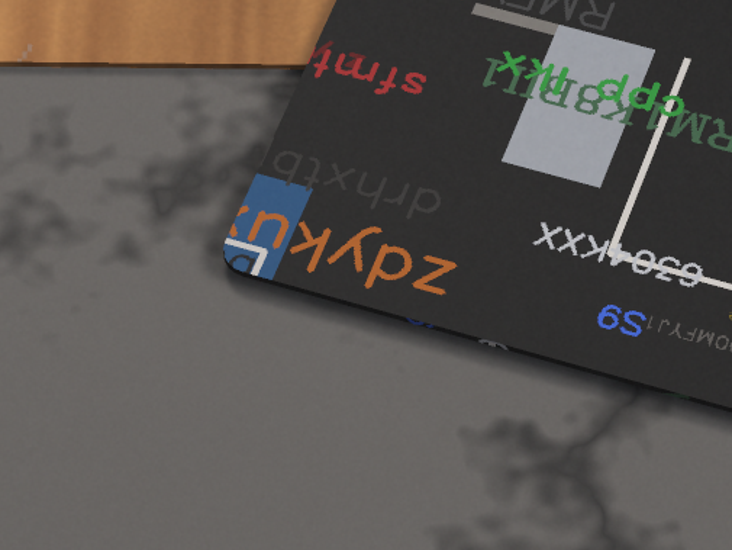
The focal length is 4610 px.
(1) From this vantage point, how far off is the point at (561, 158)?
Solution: 50.1 centimetres
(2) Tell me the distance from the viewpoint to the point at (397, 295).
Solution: 49 centimetres
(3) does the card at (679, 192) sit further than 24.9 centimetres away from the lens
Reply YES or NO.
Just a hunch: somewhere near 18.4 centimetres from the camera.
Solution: YES
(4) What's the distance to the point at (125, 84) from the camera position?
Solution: 51 centimetres
